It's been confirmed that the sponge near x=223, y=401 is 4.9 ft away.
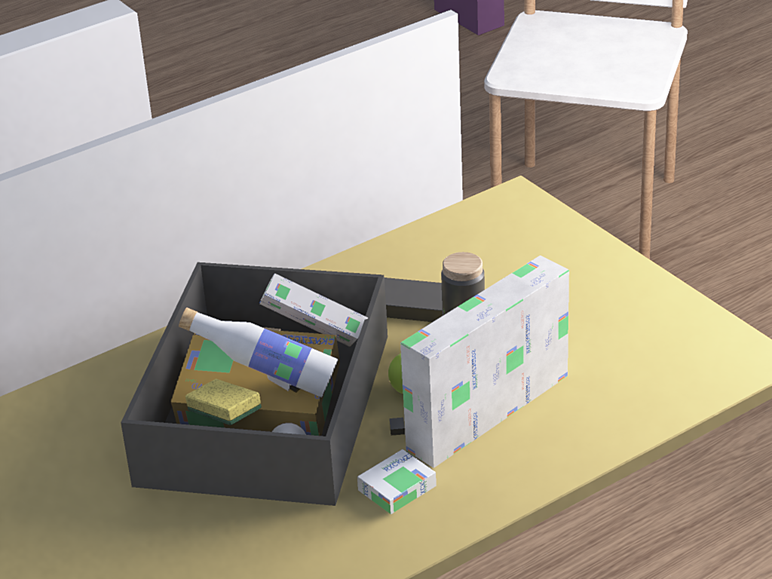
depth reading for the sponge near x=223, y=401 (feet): 4.9
